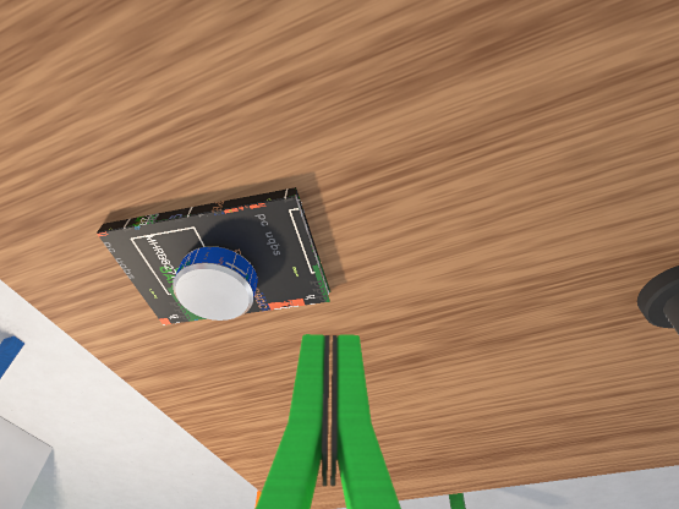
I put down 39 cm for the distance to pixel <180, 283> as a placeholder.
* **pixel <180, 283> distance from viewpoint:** 46 cm.
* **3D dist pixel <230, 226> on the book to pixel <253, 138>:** 9 cm.
